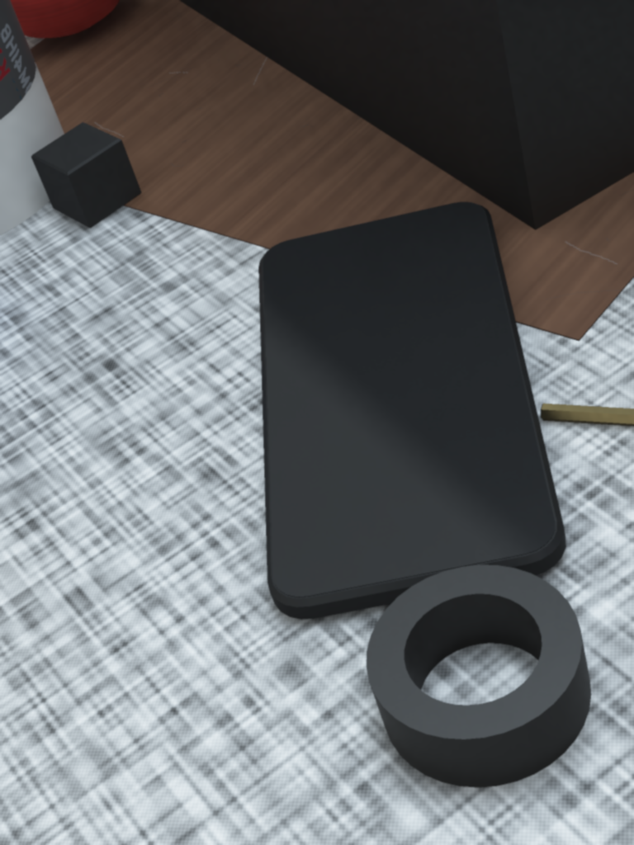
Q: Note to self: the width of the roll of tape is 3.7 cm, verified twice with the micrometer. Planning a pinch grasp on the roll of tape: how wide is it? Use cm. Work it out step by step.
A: True span ≈ 3.7 cm (given)
So the width is 3.7 cm.
